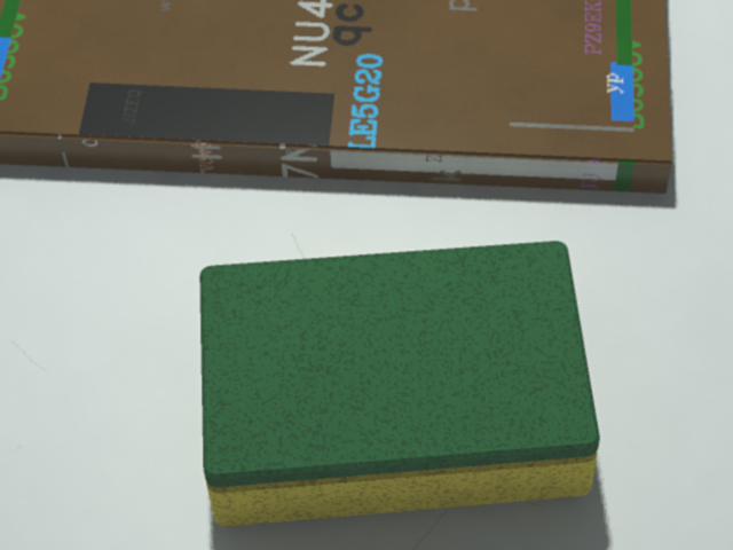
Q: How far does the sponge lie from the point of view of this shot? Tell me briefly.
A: 0.412m.
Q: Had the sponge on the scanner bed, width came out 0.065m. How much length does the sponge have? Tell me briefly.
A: 0.094m end to end.
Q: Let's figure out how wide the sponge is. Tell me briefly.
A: 0.065m wide.
